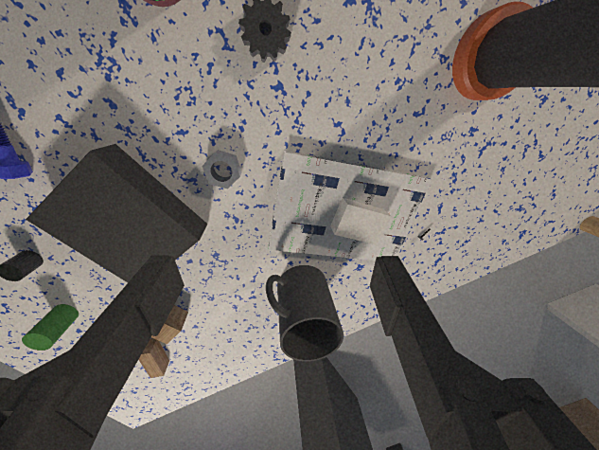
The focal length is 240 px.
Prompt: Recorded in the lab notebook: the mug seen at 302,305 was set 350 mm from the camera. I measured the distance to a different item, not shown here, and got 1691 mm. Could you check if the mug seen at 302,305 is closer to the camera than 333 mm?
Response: No.

